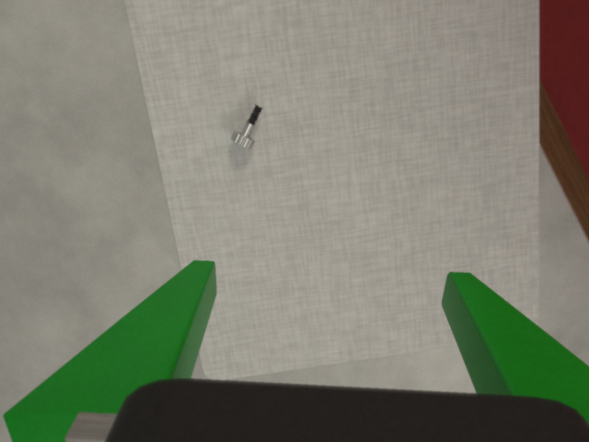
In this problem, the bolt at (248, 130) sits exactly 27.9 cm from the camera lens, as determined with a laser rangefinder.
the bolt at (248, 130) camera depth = 27.9 cm
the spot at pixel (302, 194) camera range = 30.1 cm
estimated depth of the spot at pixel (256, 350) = 32.8 cm
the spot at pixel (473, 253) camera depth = 31.8 cm
